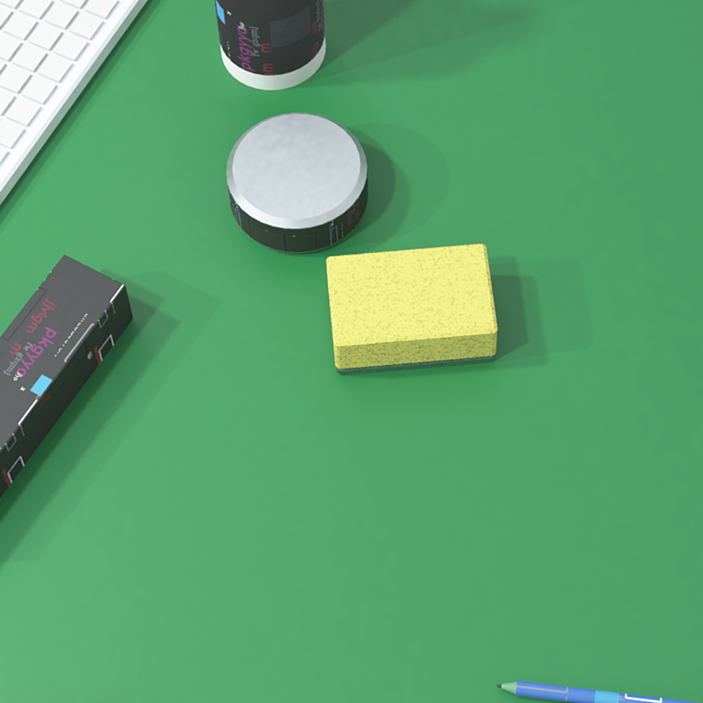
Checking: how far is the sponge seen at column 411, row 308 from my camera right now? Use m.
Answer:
It's 1.167 metres away.
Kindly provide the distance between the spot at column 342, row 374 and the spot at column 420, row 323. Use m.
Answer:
Roughly 0.059 metres in a straight line.
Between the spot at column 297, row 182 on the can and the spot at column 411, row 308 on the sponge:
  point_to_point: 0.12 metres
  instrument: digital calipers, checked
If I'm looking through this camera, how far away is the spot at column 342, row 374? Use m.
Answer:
The camera is 1.27 metres from the spot at column 342, row 374.
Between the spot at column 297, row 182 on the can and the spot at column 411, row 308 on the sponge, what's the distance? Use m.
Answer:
You said it's 0.12 metres.
